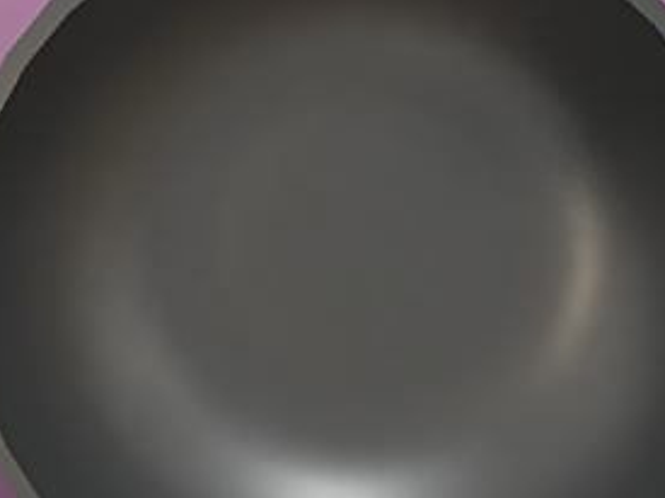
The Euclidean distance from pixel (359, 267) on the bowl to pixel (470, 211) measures 20 millimeters.
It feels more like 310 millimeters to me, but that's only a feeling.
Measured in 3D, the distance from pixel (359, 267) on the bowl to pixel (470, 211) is 20 millimeters.
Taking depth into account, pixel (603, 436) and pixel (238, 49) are 83 millimeters apart.
